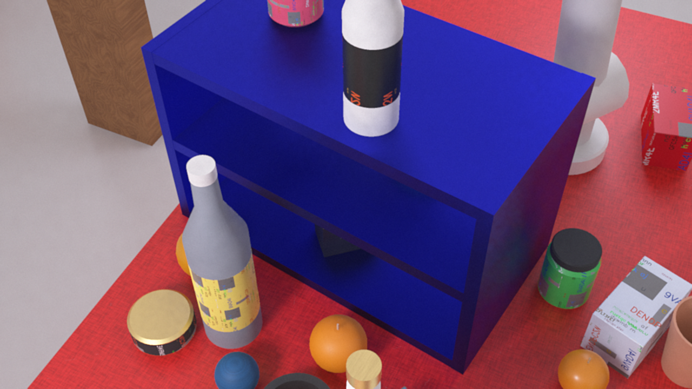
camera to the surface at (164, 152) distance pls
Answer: approx. 221.2 cm
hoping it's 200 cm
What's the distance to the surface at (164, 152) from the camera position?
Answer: approx. 221.2 cm
